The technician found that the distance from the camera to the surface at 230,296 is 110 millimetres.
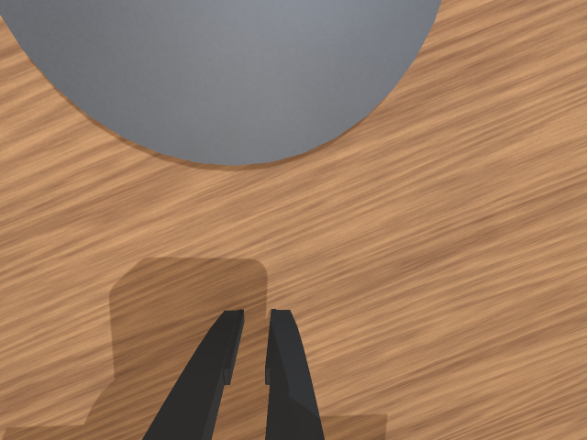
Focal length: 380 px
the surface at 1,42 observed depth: 85 millimetres
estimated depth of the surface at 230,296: 110 millimetres
